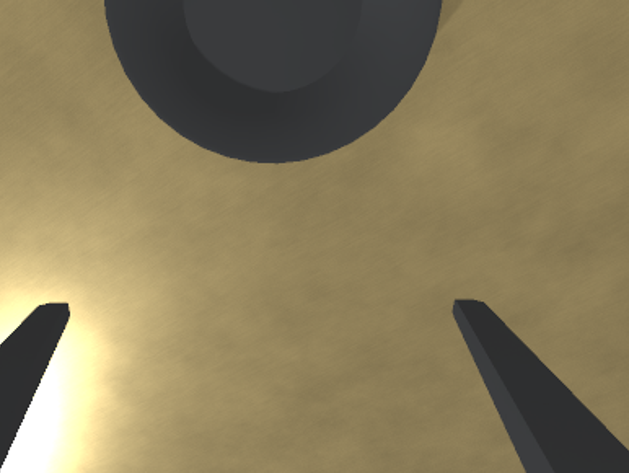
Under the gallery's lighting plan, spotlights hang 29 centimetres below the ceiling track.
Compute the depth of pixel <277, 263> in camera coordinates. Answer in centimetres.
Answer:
32.4 centimetres
